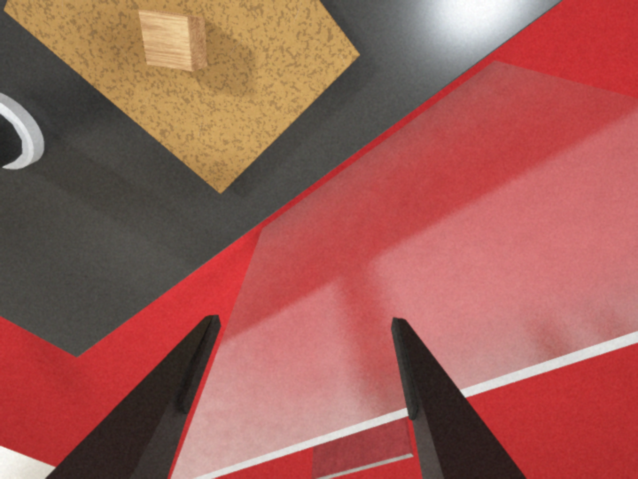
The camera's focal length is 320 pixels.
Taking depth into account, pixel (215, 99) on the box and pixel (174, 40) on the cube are 70 millimetres apart.
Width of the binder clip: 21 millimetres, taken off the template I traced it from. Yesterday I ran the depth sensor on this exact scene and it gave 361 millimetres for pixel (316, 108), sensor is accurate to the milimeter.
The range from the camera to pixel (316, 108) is 361 millimetres.
